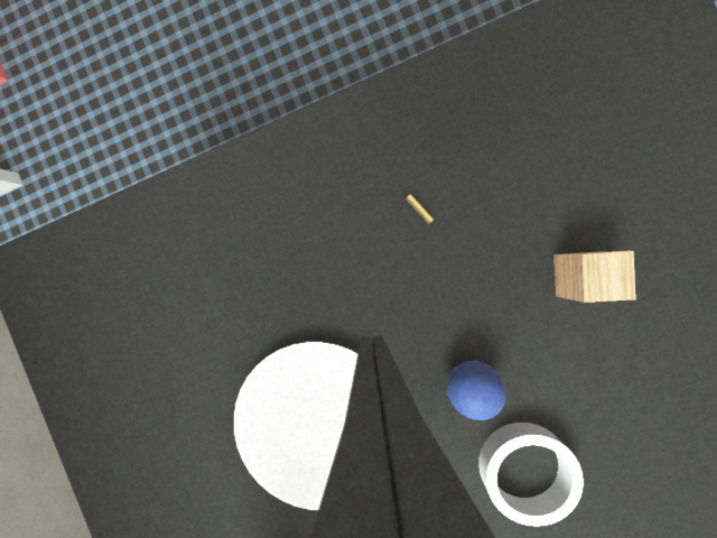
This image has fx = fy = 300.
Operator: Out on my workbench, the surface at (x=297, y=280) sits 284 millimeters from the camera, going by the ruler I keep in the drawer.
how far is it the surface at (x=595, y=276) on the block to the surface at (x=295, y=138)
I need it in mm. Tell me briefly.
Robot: 280 millimeters
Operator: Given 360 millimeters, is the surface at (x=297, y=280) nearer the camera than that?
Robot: Yes
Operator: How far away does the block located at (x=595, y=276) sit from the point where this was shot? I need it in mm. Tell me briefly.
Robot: 228 millimeters.
